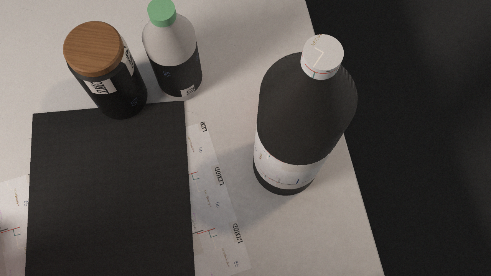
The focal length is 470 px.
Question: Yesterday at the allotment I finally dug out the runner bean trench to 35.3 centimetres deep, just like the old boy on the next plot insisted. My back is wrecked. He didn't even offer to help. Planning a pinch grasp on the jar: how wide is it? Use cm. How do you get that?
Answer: Depth ≈ 54.7 cm
Endpoints: (83, 87), (130, 52)
Span in pixels = √((130 − 83)² + (87 − 52)²) = 59 px
Real span = depth × span in pixels ÷ focal length = 54.7 × 59 ÷ 470 = 6.9 cm
